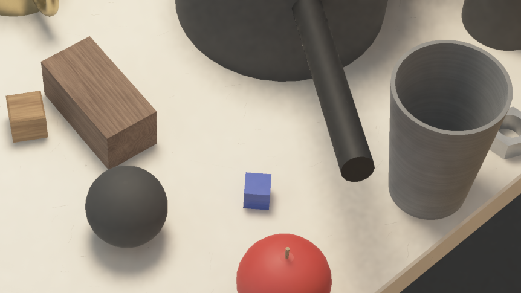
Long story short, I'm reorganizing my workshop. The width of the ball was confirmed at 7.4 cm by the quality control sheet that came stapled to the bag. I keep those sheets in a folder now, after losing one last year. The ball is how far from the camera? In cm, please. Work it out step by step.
Actual size ≈ 7.4 cm (your figure)
Edge pixels: (85, 206), (167, 206)
Apparent size = 167 − 85 = 82 px
Focal length ≈ 1510 px
Depth = focal length × actual size / apparent size = 1510 × 7.4 / 82 = 136.3 cm
